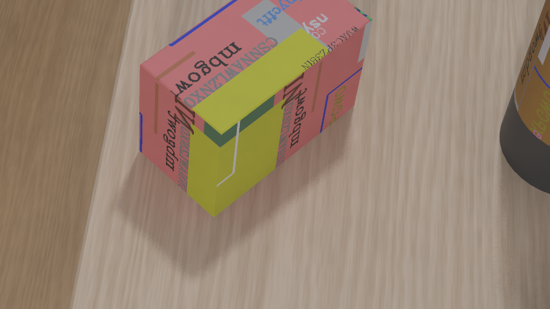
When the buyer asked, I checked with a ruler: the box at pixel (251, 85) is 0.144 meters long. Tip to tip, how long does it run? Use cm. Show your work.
Physical span = 14.4 cm (given)
No estimate is needed, so the answer is 14.4 cm.
